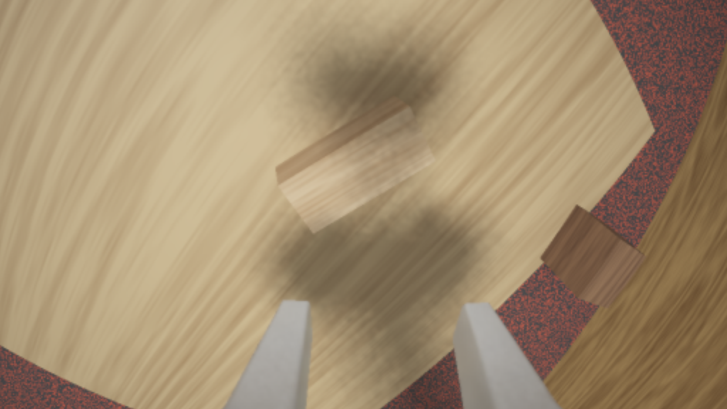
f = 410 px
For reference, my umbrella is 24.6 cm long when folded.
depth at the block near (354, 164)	16.2 cm
